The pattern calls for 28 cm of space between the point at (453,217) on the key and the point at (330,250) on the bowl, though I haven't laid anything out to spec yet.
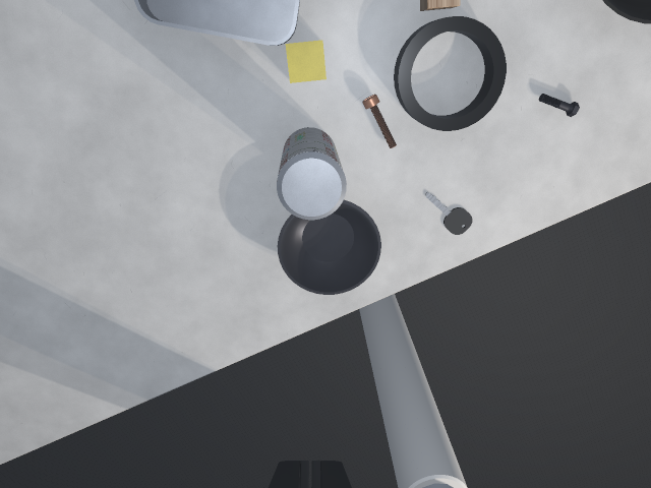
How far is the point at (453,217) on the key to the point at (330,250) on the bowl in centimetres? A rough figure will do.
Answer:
14 cm
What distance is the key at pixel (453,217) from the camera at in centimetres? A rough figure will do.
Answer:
52 cm
